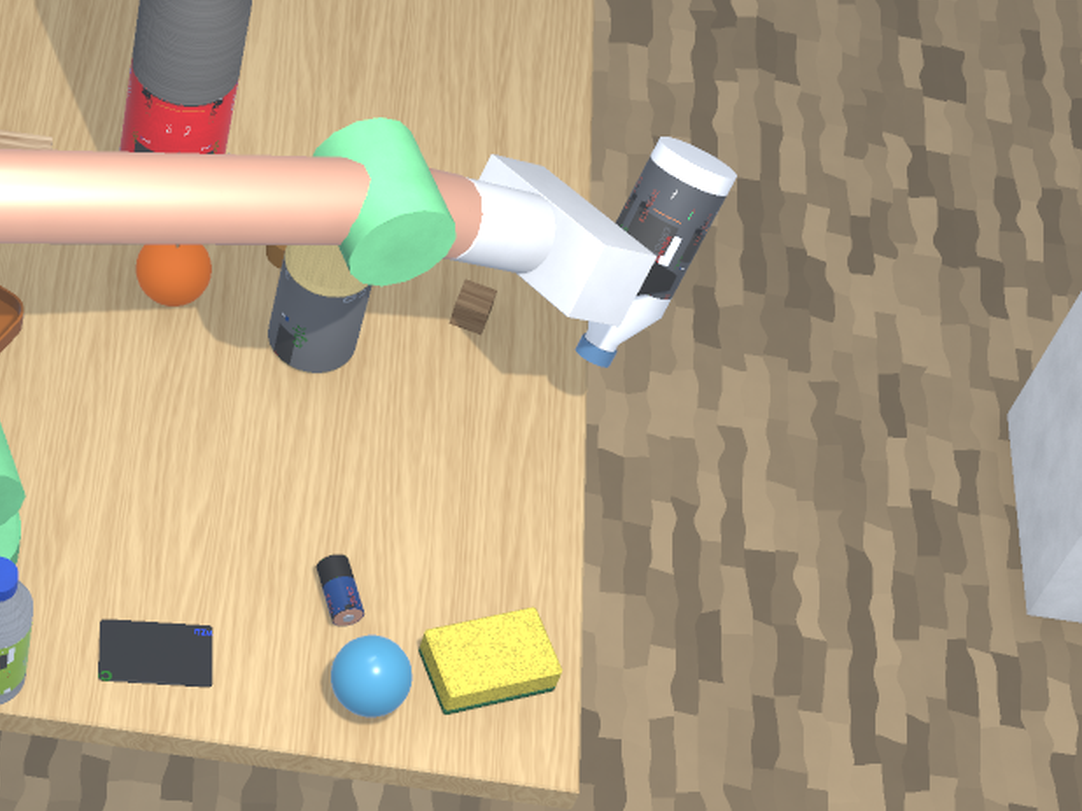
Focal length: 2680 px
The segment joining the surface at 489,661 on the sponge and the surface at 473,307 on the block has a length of 0.3 m.
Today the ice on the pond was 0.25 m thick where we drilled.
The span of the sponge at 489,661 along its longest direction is 0.1 m.
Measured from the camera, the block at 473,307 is 2.2 m away.
